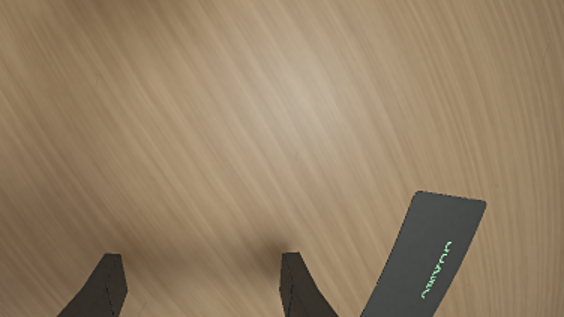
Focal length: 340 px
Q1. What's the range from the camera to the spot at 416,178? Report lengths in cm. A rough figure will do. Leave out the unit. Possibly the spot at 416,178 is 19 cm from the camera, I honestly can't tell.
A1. 16

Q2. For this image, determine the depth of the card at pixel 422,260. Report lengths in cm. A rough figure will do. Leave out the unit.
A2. 17

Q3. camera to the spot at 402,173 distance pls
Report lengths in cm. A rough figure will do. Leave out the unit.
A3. 15

